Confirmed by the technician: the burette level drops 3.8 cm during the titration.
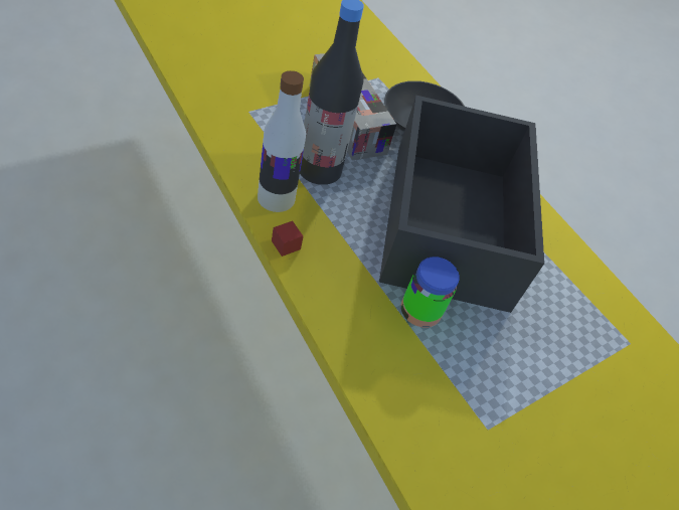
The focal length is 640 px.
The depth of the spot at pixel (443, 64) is 240.8 cm.
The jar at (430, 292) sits 84.5 cm from the camera.
